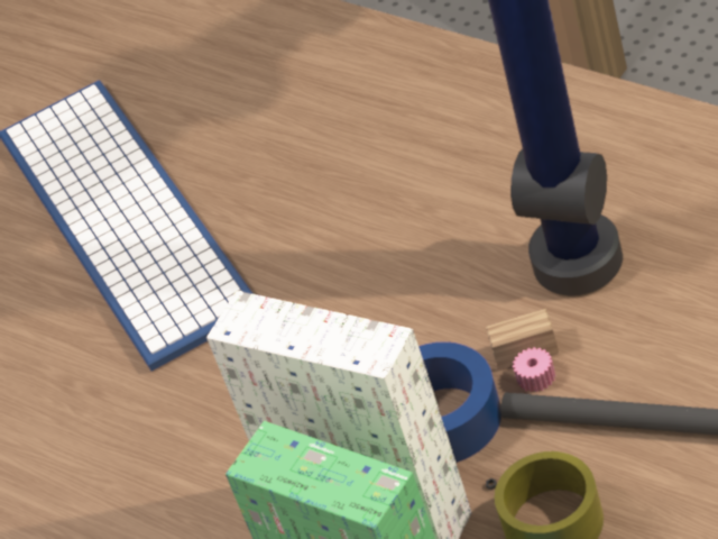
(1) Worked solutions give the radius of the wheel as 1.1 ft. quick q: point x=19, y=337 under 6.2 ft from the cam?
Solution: No
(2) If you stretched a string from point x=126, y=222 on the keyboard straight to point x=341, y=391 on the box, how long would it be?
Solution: 1.9 ft
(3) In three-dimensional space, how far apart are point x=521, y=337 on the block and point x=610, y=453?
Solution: 0.5 ft
